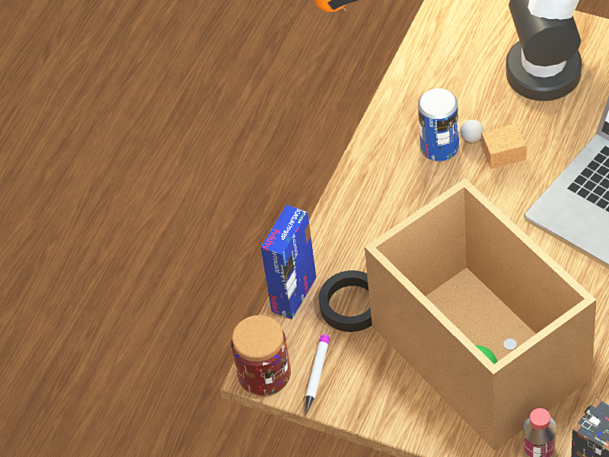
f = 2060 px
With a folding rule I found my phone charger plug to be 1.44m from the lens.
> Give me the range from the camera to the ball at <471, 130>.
about 3.48m
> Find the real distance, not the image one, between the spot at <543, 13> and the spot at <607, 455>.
about 0.82m
